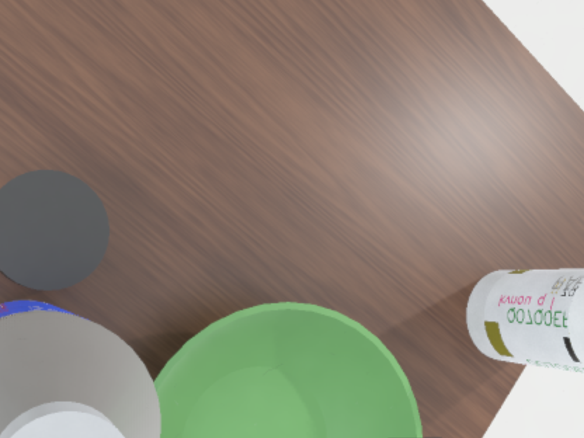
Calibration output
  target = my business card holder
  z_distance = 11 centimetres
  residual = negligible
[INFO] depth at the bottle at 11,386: 17 centimetres.
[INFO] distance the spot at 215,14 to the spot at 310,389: 18.7 centimetres.
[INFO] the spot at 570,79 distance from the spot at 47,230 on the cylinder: 150.5 centimetres.
